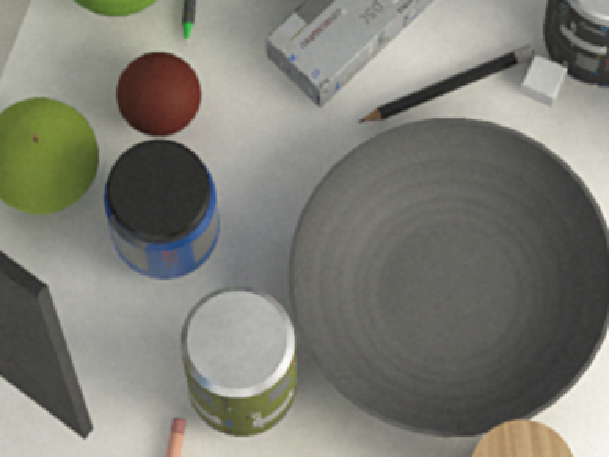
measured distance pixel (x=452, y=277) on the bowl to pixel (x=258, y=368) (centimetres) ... 19
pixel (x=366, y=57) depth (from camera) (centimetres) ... 224
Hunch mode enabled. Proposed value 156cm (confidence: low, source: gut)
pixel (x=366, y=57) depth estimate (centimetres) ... 224
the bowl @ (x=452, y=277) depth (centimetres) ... 222
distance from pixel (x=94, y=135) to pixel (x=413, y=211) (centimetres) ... 20
